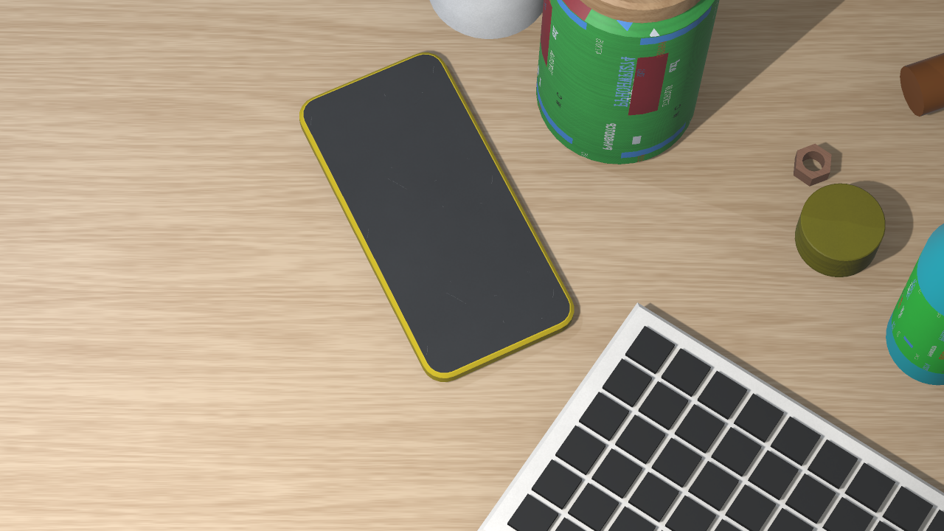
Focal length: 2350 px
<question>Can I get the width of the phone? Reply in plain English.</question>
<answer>3 inches</answer>
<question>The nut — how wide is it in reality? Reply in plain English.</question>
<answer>I'd say 0.7 inches.</answer>
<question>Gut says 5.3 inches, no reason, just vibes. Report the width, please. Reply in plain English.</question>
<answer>It measures about 0.7 inches.</answer>
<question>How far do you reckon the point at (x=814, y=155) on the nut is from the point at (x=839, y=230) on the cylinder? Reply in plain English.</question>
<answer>Around 1.9 inches.</answer>
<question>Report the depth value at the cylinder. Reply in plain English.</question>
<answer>Its depth is about 42.2 inches.</answer>
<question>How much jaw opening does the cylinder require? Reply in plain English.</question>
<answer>I'd say 1.5 inches.</answer>
